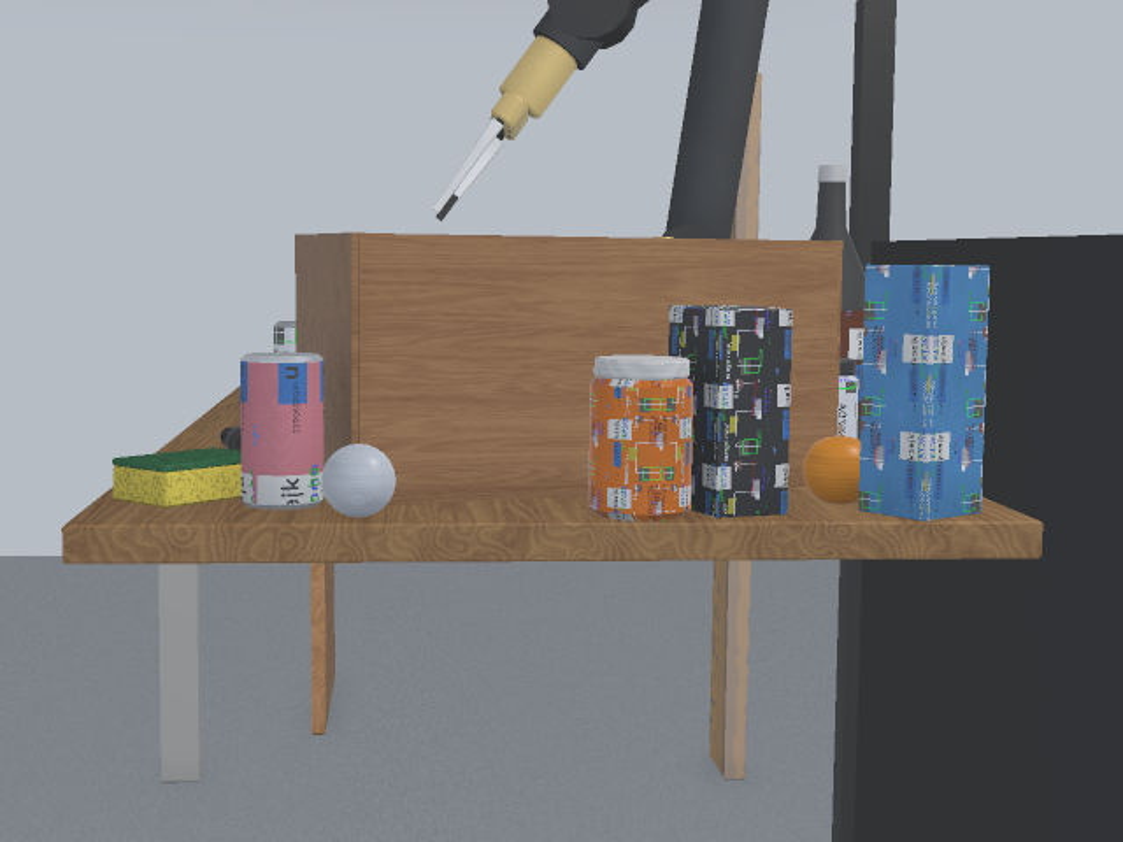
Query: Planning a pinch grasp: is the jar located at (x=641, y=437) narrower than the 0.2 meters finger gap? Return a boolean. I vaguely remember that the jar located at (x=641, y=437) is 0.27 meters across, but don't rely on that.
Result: True
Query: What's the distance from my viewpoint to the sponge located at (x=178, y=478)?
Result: Around 1.32 meters
